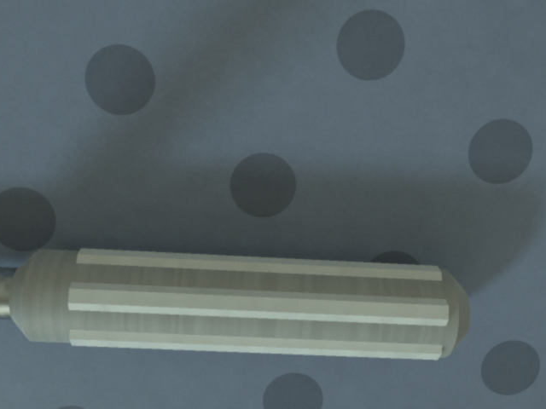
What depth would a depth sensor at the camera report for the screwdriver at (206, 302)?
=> 9.4 cm
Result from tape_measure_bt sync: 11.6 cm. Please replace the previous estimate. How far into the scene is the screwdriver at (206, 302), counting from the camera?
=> 11.6 cm
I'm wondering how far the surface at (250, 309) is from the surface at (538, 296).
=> 7 cm
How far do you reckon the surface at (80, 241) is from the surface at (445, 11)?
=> 9.1 cm
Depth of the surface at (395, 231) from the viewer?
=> 13.5 cm
